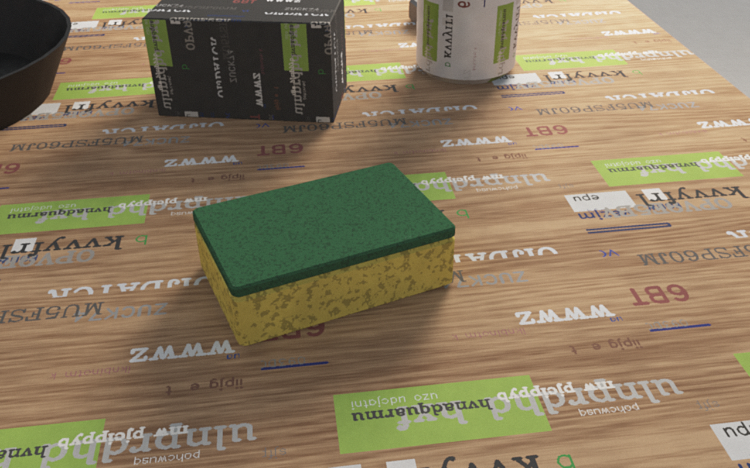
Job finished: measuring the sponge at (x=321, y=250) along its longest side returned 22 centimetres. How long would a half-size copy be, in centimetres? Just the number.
11
